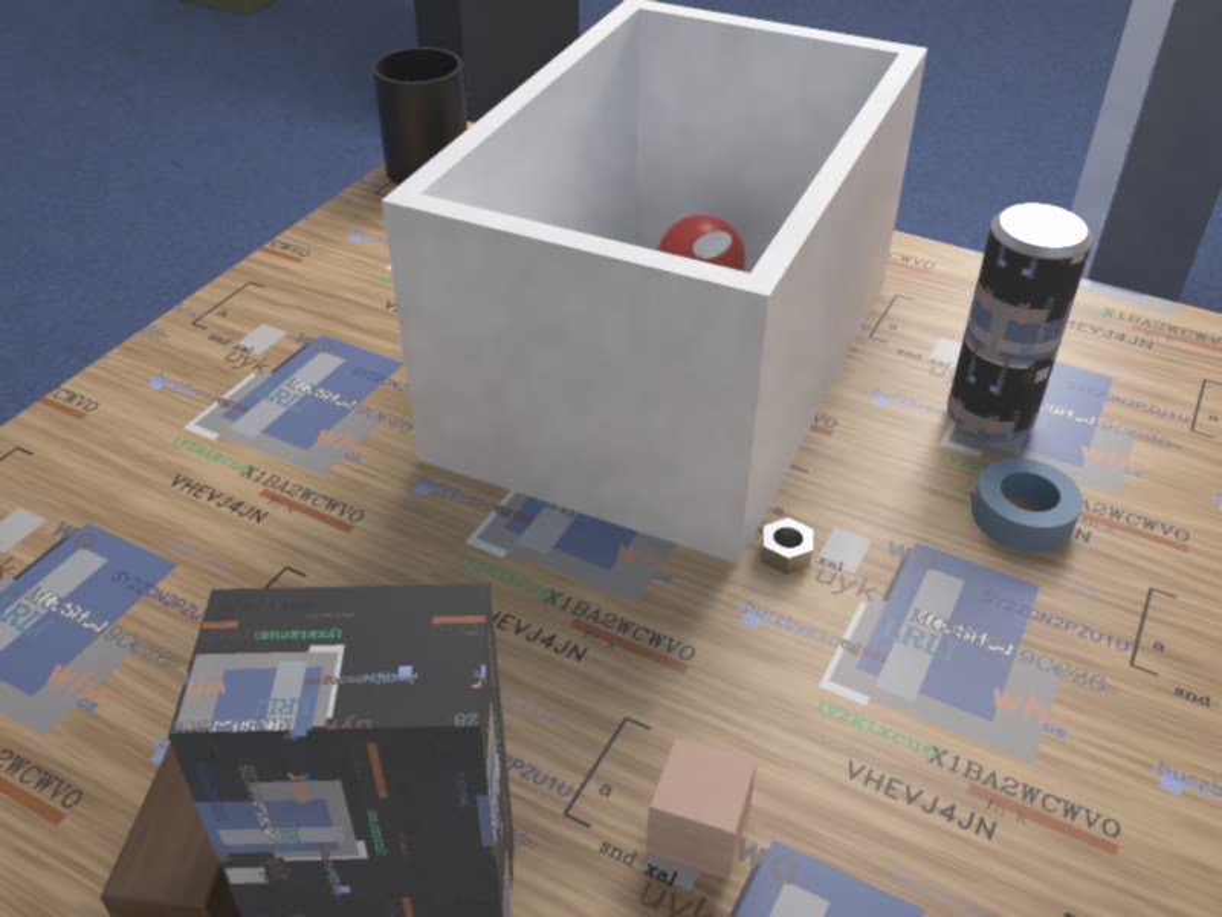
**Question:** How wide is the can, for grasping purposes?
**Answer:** 52 millimetres

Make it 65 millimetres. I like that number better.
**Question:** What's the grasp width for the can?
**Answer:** 52 millimetres

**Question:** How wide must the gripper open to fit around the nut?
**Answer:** 26 millimetres

